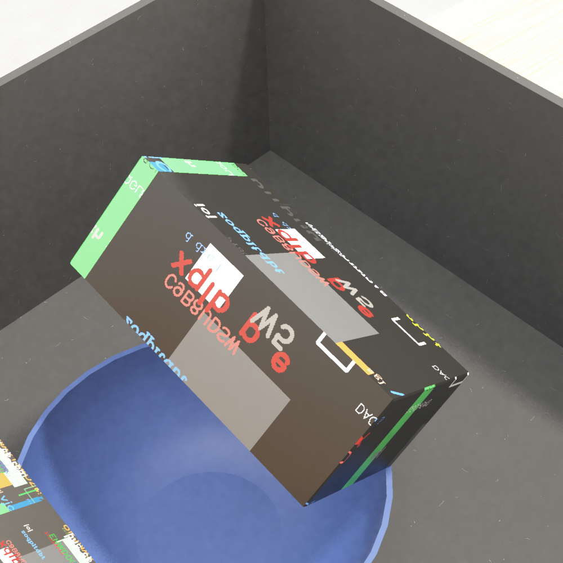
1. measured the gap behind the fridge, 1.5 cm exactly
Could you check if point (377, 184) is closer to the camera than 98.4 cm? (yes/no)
yes
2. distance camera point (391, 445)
roughly 57.1 cm
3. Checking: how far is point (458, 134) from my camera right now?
roughly 69.3 cm
